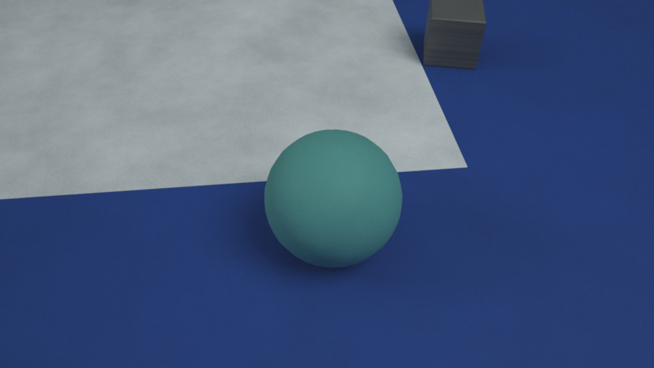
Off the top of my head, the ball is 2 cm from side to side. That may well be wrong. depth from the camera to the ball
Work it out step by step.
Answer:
Actual size ≈ 5.4 cm
Edge pixels: (276, 160), (390, 236)
Size in the image = √((390 − 276)² + (236 − 160)²) = 137 px
Focal length ≈ 540 px
Distance from the camera = focal length × actual size / size in the image = 540 × 5.4 / 137 = 21.3 cm
